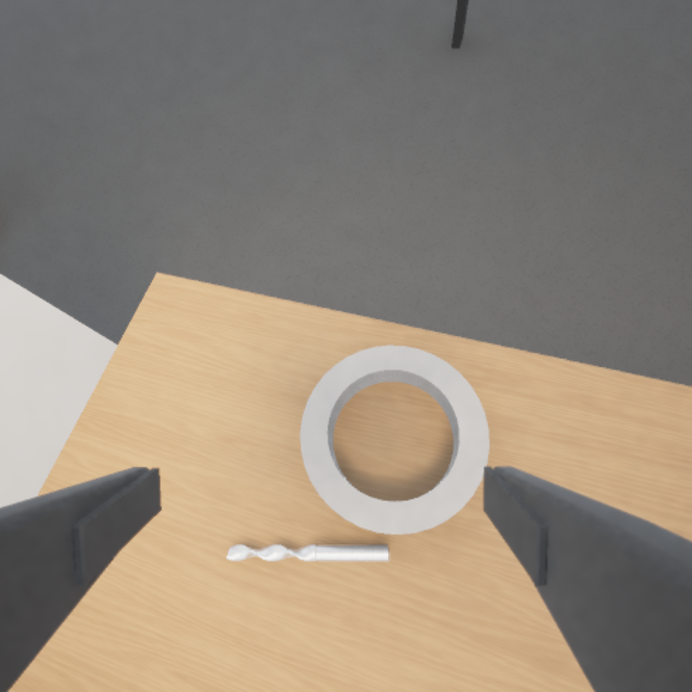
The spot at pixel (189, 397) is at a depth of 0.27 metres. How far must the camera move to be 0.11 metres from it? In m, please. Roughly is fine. 0.16 metres.
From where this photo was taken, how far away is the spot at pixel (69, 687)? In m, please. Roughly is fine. ~0.21 metres.
